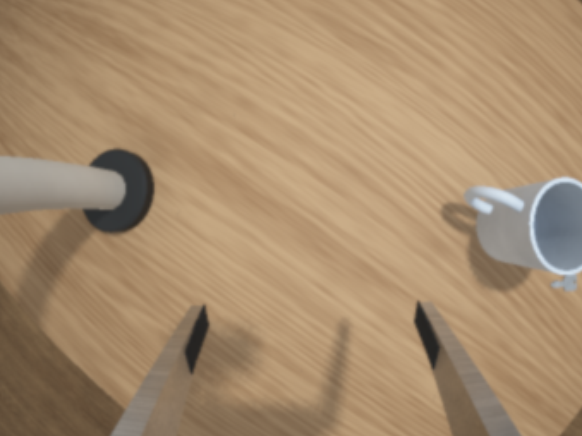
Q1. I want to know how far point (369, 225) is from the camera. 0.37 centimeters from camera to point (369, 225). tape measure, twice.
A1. It looks closer to 34.1 centimeters, so I'd double-check that 0.37 centimeters.

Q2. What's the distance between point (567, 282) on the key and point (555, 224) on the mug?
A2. ~8.6 centimeters

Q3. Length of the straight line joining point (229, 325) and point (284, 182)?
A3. ~15.3 centimeters

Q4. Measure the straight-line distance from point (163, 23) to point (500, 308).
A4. ~49.1 centimeters

